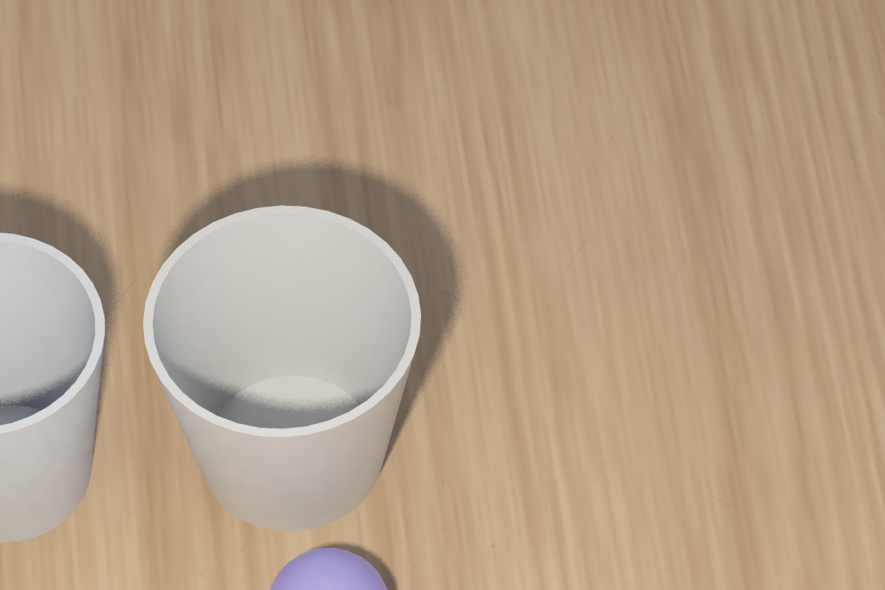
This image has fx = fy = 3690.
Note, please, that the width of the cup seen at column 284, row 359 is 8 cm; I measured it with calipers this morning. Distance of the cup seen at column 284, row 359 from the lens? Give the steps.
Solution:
Actual size = 8.0 cm (as stated)
Endpoints: (143, 325), (400, 399)
Size in the image = √((400 − 143)² + (399 − 325)²) = 267 px
Distance from the camera = focal length × actual size / size in the image = 3690 × 8.0 / 267 = 110.6 cm
